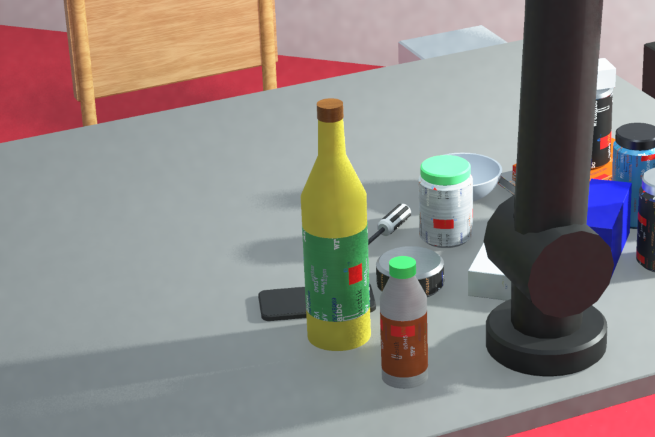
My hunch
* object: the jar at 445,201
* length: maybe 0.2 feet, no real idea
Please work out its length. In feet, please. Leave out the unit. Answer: 0.4
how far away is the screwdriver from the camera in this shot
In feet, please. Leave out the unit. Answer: 7.9
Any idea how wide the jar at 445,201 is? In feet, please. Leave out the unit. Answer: 0.2
